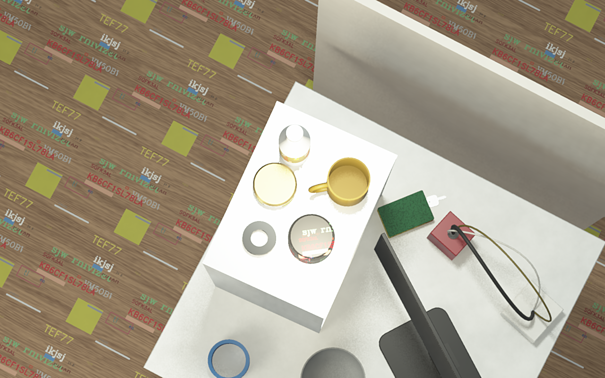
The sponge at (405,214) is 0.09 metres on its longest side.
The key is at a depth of 3.63 metres.
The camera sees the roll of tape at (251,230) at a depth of 3.07 metres.
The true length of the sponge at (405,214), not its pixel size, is 0.09 metres.
